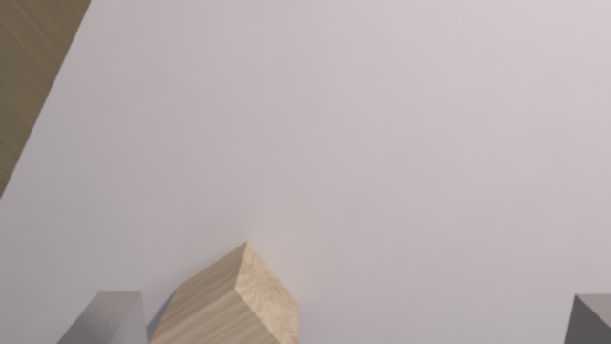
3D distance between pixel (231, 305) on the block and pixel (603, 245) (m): 0.19
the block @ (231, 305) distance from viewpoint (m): 0.18
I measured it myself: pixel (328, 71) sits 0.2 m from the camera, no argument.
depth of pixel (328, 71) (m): 0.2
